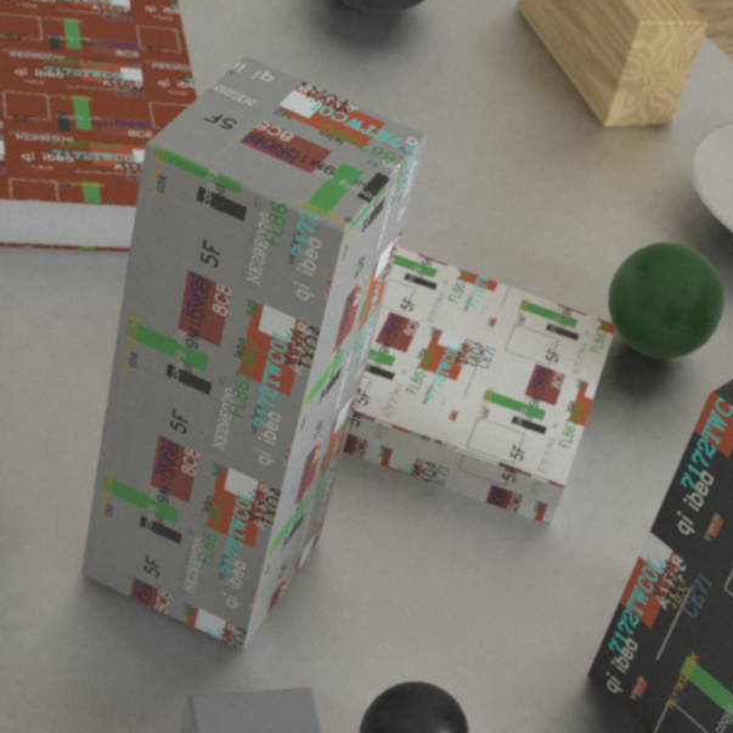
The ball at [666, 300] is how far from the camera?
around 33.3 inches
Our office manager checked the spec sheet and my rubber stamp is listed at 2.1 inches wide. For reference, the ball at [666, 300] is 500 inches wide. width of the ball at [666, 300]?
Roughly 2.2 inches. The 500 inches figure must have the wrong number or unit.
